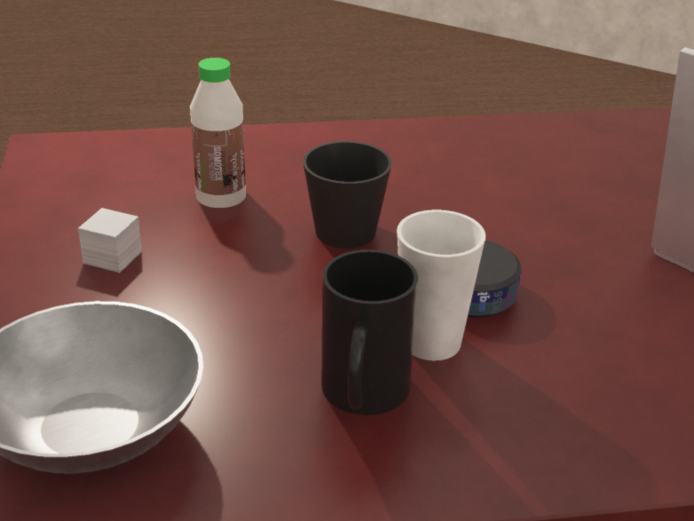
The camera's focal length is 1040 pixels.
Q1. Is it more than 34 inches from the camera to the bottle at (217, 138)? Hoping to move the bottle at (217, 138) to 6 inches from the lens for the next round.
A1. yes

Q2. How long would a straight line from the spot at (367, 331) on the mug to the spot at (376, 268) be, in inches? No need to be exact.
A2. 3 inches

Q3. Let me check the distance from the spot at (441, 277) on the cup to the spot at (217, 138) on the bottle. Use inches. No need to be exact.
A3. 13 inches

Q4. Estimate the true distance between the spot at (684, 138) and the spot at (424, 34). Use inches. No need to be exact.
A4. 109 inches

